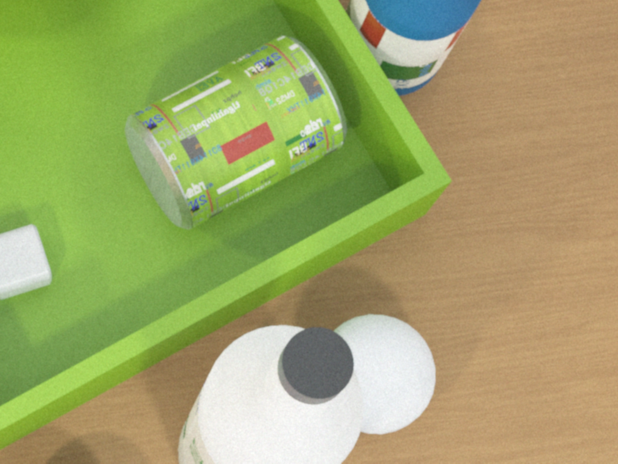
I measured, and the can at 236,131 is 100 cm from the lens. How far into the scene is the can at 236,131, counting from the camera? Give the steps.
Depth ≈ 100.0 cm, as given
There's nothing to calculate: the depth is 100.0 cm.
